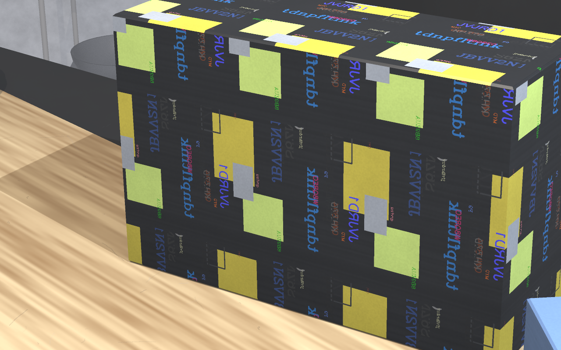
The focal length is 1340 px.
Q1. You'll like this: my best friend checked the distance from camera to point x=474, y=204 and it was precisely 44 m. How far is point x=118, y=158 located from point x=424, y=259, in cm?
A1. Just about 22.8 cm.

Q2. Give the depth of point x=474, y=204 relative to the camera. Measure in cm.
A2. It looks closer to 44.1 cm, so I'd double-check that 44 m.

